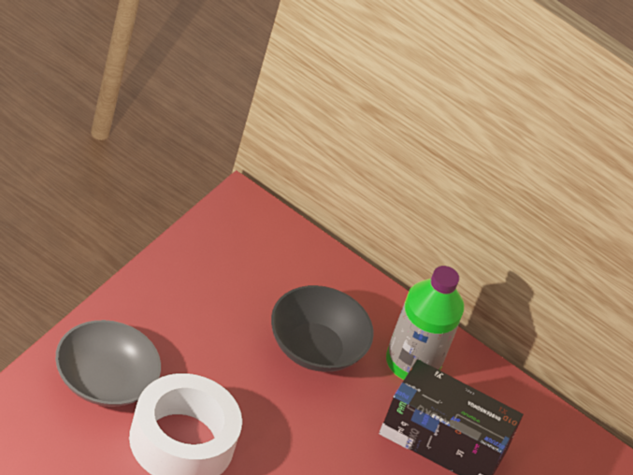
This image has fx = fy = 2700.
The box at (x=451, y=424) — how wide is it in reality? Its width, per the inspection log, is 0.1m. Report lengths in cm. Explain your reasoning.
Real span = 10.0 cm (your figure)
There's nothing to calculate: the width is 10.0 cm.
